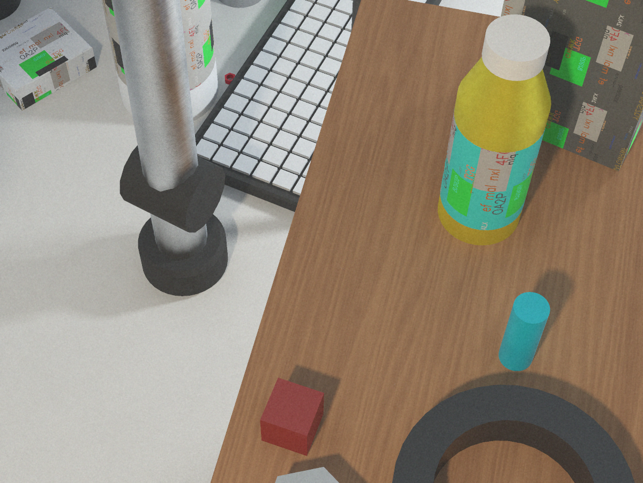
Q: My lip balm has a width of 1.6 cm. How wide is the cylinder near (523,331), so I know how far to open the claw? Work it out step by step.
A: Depth ≈ 54.9 cm
Edge pixels: (506, 325), (540, 337)
Span in the image = √((540 − 506)² + (337 − 325)²) = 36 px
Focal length ≈ 1120 px
Physical span = depth × span in the image / focal length = 54.9 × 36 / 1120 = 1.8 cm
